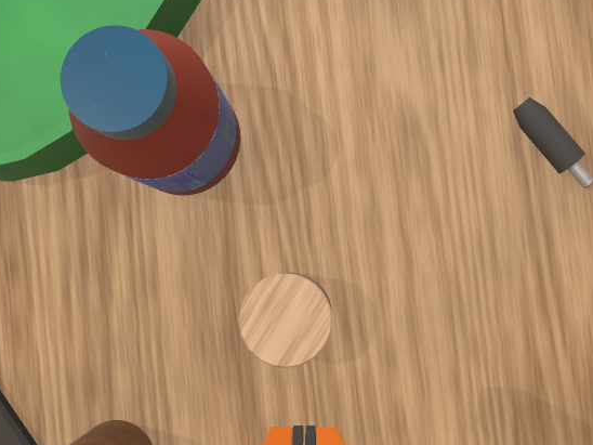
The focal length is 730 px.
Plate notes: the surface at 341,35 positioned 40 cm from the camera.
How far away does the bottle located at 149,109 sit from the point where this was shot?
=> 27 cm
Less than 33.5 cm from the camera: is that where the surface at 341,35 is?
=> no
